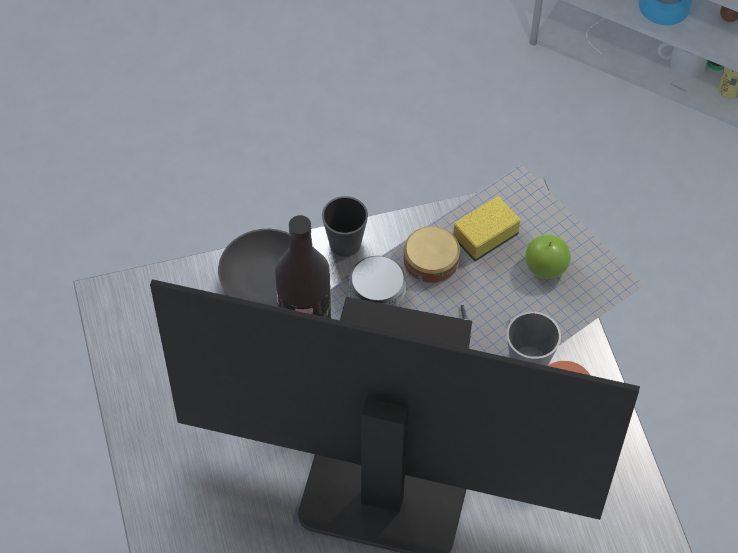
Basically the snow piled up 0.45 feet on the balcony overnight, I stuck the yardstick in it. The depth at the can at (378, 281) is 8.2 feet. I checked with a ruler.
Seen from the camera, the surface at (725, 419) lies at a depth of 11.2 feet.
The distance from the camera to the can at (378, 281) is 8.2 feet.
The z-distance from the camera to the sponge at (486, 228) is 8.3 feet.
